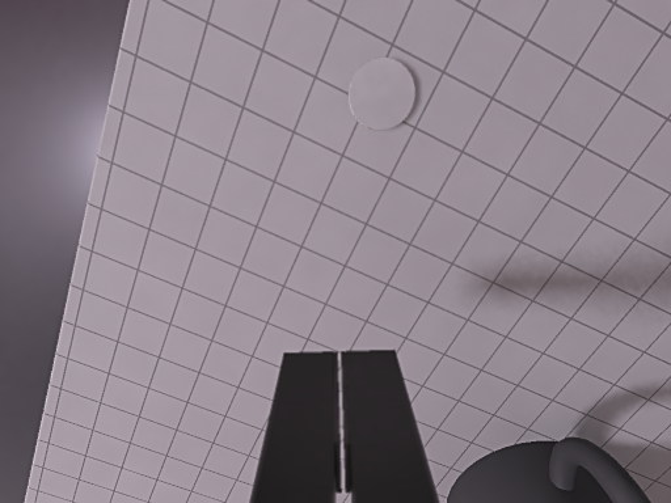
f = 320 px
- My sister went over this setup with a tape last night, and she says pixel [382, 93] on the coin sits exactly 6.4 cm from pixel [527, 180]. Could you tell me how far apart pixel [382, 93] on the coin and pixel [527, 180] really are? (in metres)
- 0.064 meters.
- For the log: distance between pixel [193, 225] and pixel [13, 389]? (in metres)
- 1.402 meters.
